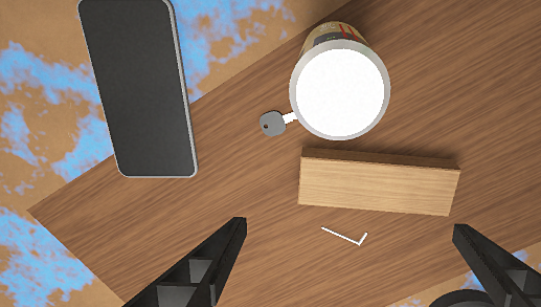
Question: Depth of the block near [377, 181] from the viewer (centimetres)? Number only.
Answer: 32.6

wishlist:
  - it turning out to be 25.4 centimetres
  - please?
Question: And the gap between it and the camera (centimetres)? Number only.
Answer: 32.6

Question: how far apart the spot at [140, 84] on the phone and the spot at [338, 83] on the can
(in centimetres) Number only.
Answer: 20.7

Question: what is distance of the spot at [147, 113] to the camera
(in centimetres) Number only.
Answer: 35

